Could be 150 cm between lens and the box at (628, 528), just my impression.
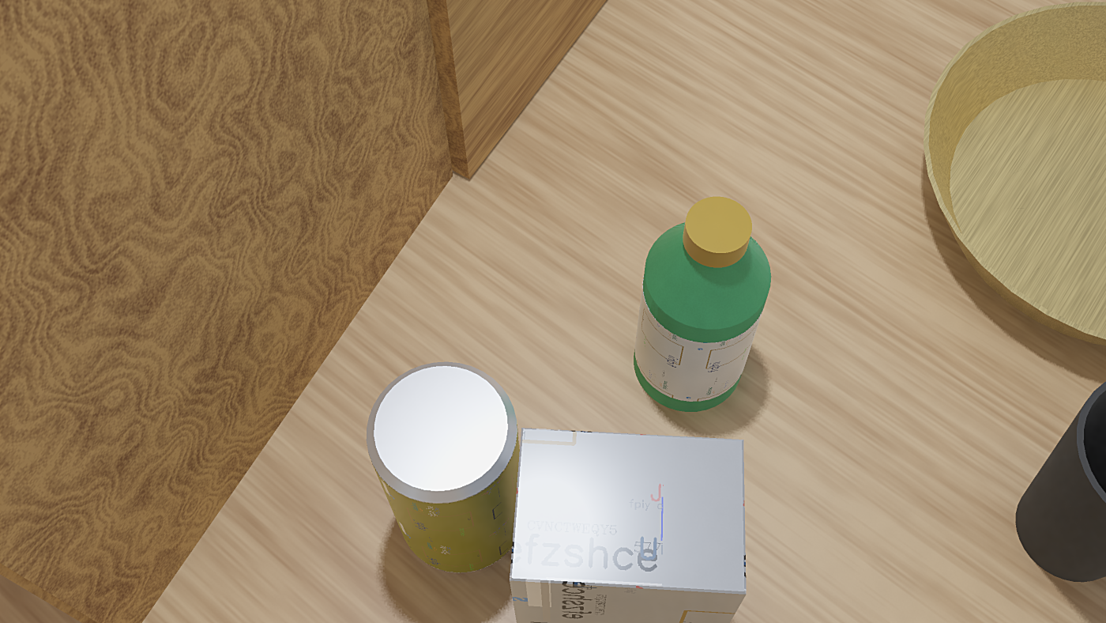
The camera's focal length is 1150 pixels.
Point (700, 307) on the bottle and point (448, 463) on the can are 14 cm apart.
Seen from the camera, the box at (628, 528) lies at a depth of 43.1 cm.
